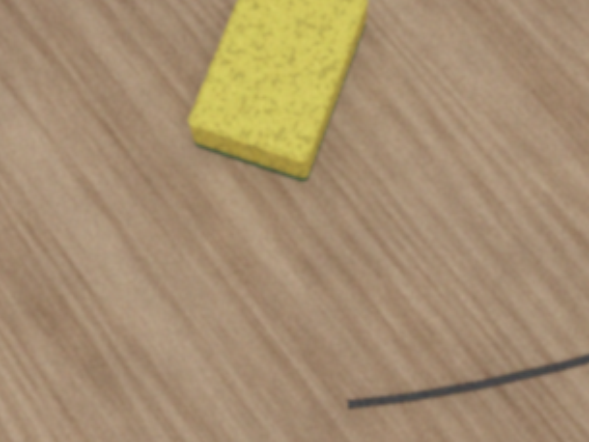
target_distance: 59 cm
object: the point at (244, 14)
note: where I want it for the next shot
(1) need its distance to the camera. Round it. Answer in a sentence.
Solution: The range from the camera to the point at (244, 14) is 67 cm.
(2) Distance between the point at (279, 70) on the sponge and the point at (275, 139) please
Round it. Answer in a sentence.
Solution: Between the point at (279, 70) on the sponge and the point at (275, 139), the distance is 4 cm.
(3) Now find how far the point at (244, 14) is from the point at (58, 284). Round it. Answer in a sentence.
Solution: The 3D distance between the point at (58, 284) and the point at (244, 14) comes to 17 cm.
